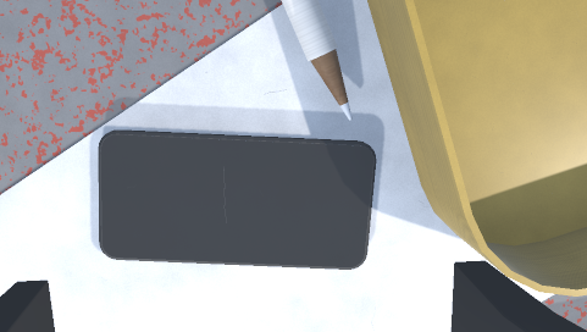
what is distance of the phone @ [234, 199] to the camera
Approximately 34.5 cm.
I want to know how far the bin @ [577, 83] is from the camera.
Somewhere near 35.4 cm.
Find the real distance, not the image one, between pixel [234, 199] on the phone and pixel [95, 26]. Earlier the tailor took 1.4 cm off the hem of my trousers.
12 cm or so.
